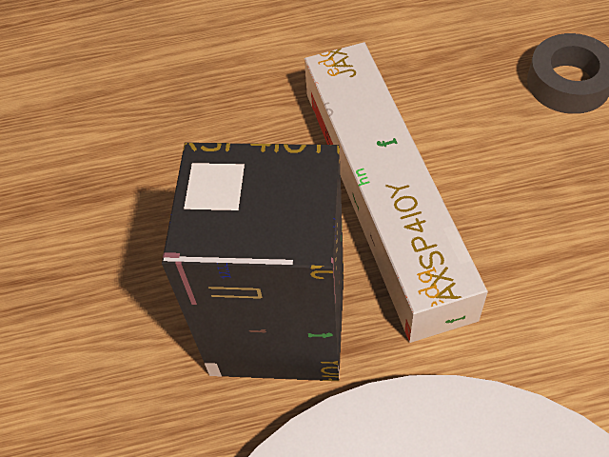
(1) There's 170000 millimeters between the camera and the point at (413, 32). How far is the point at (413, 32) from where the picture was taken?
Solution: Roughly 572 millimeters. The 170000 millimeters figure must have the wrong number or unit.
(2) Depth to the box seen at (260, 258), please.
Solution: Close to 327 millimeters.
